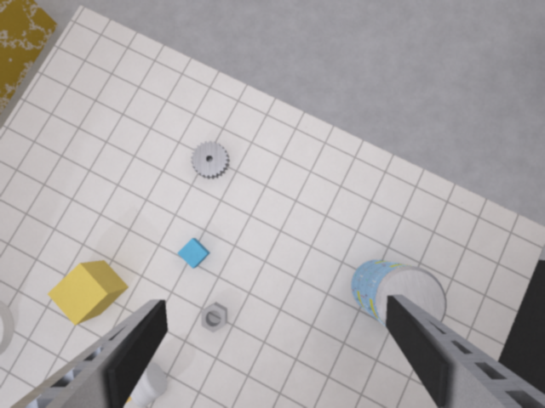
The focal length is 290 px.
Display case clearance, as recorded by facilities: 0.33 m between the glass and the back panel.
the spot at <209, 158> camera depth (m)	0.437
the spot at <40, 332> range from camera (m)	0.412
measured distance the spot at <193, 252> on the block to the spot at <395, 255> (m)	0.284
